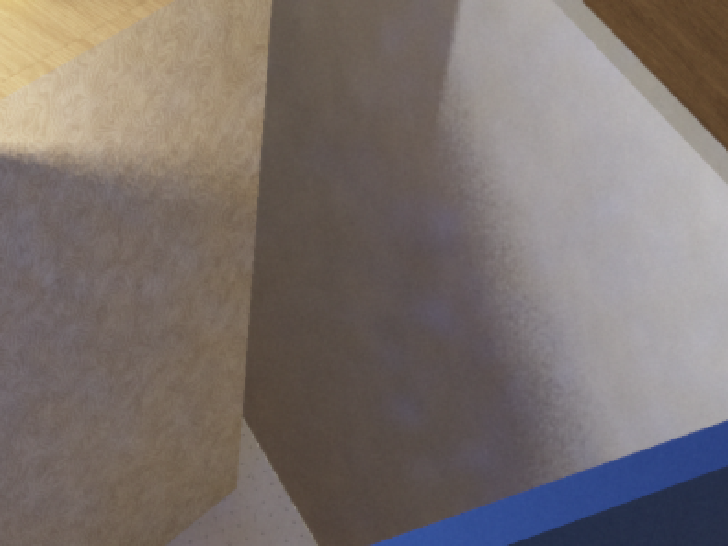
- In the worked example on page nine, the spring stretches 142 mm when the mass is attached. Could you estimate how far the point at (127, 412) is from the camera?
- 1113 mm
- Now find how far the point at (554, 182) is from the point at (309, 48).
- 430 mm
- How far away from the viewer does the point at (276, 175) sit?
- 1813 mm
